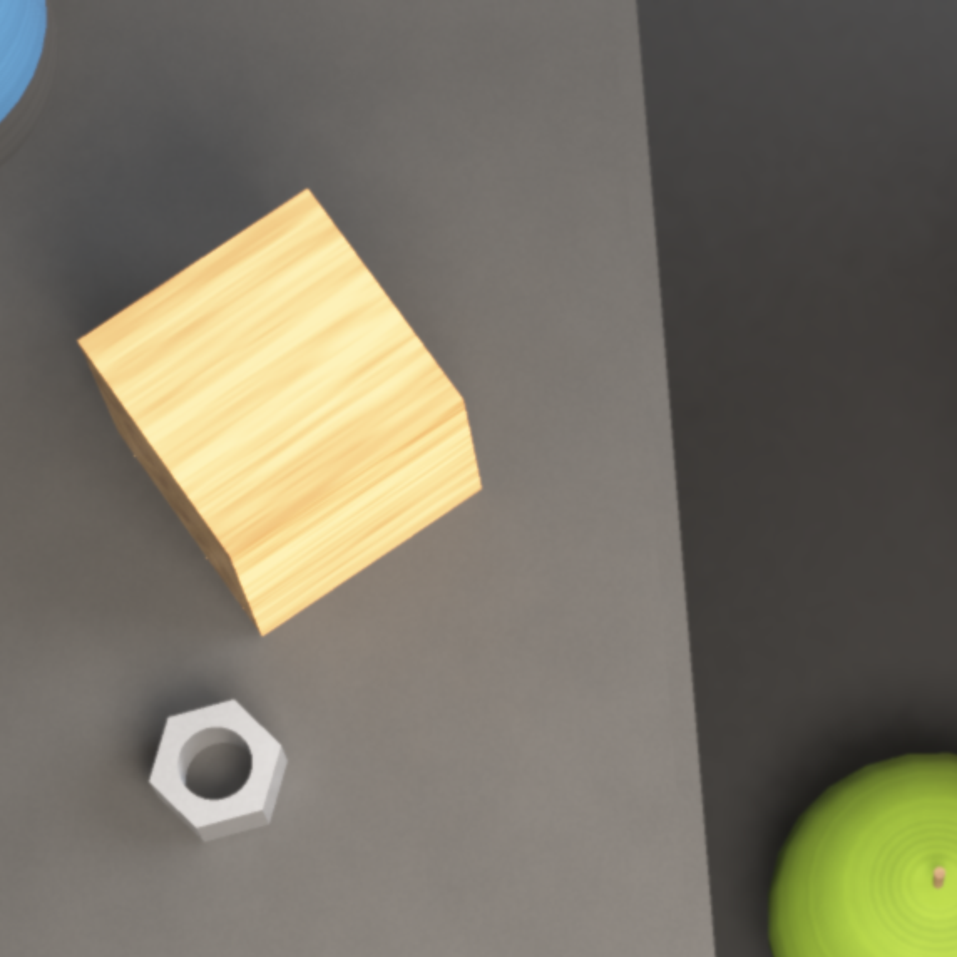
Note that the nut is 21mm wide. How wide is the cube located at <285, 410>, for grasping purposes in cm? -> 4.5
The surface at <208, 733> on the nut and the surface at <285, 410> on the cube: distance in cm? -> 5.3
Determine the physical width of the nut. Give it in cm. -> 2.1
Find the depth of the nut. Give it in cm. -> 63.1
